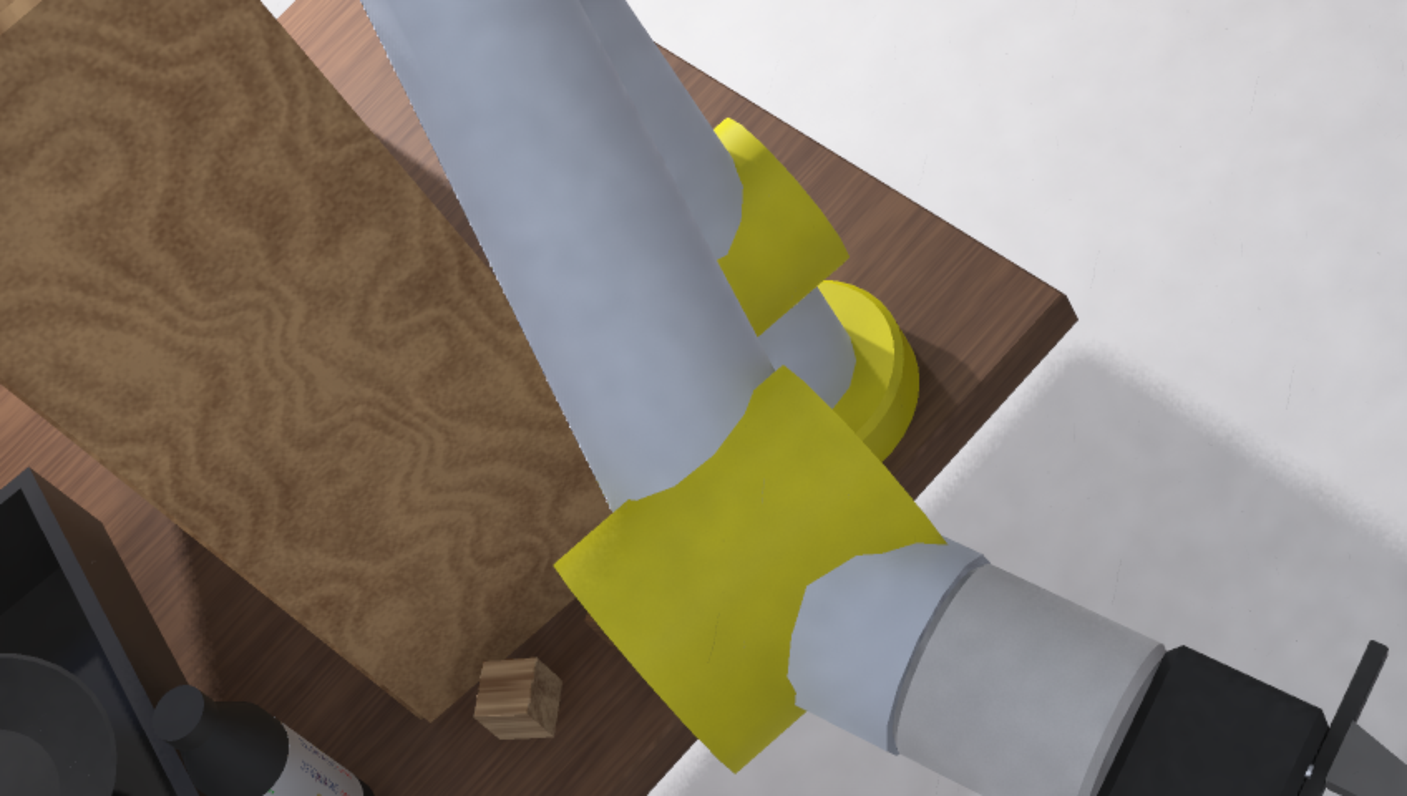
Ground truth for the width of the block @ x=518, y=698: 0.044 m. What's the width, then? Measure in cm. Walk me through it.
Actual span = 4.4 cm (from the question)
Answer: 4.4 cm
